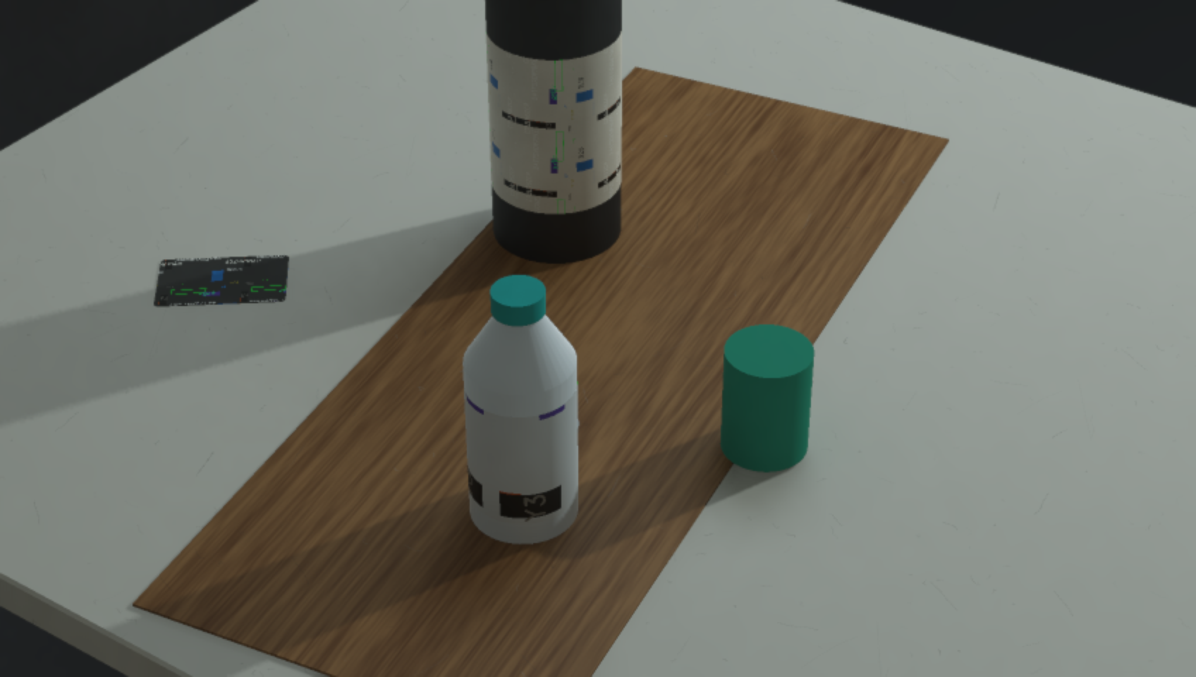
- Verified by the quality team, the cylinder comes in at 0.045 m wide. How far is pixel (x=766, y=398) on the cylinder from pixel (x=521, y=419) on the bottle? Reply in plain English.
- It comes to 0.137 m.
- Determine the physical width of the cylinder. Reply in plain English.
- 0.045 m wide.
